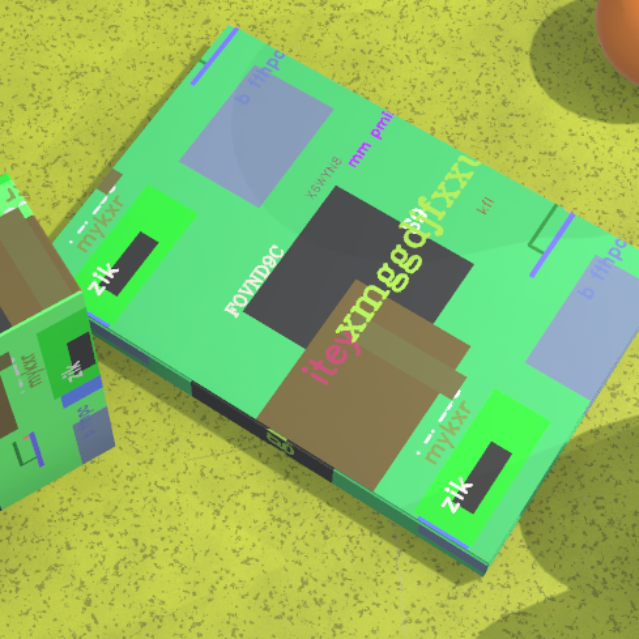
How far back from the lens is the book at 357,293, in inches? 32.3
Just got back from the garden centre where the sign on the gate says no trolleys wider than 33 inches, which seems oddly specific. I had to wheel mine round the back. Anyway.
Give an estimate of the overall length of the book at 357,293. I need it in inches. 9.6
